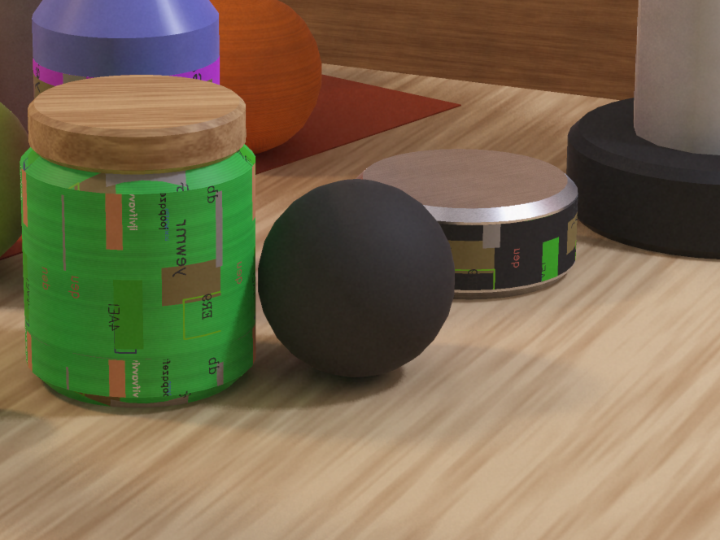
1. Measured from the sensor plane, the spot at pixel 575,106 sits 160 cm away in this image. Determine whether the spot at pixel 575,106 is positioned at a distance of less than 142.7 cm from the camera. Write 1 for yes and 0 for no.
0
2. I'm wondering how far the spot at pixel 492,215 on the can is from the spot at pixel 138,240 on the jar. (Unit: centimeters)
21.2 cm
